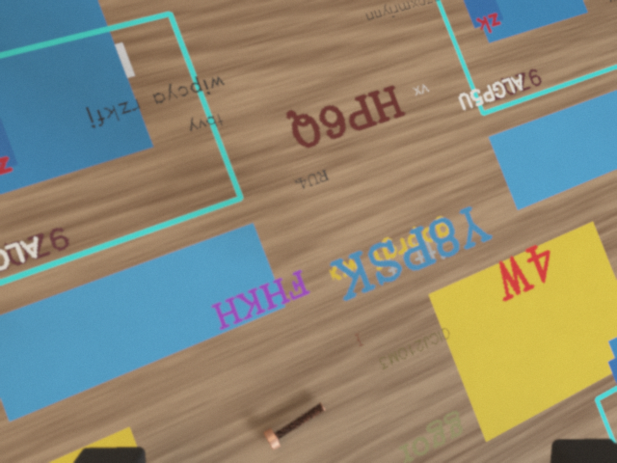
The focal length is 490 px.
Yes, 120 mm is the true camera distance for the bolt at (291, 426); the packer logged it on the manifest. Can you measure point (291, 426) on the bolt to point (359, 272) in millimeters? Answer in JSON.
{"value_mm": 43}
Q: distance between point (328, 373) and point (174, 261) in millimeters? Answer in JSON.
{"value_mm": 49}
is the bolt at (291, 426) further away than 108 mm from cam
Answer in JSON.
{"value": true}
